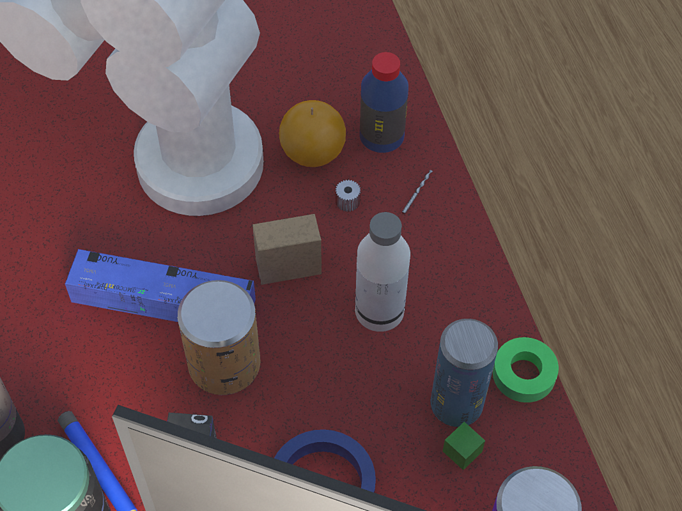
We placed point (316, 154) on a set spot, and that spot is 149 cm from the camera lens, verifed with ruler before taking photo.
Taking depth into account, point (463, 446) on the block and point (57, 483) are 43 cm apart.
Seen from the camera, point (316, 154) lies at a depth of 149 cm.
